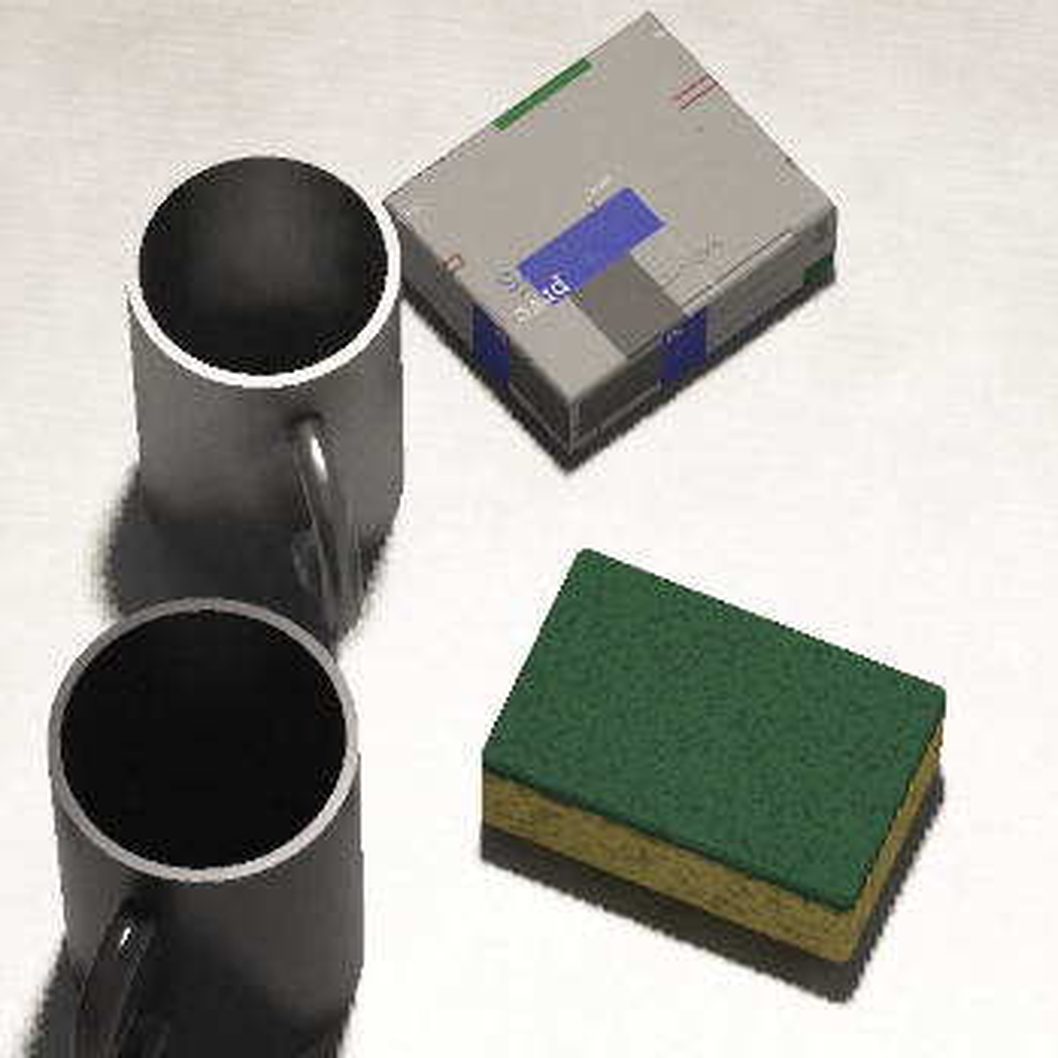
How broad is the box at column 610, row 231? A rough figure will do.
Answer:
roughly 0.1 meters
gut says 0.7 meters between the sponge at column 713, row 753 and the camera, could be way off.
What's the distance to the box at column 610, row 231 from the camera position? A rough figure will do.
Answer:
2.1 meters.
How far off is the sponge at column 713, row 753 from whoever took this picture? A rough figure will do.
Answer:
Approximately 2.1 meters.
